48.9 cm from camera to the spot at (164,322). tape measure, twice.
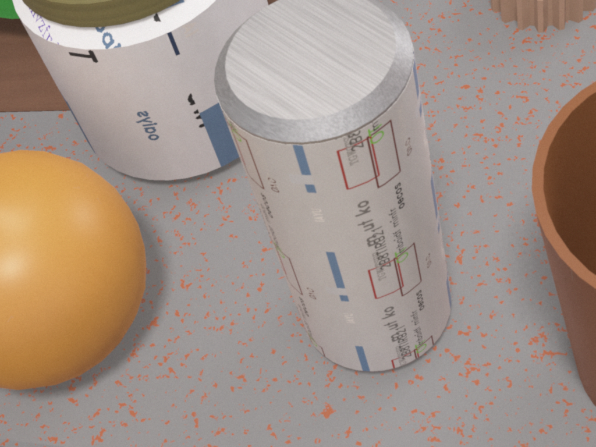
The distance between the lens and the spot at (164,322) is 48.9 cm.
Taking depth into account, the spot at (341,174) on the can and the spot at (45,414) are 20.4 cm apart.
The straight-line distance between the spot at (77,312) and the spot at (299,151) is 13.7 cm.
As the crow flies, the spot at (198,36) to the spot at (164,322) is 12.6 cm.
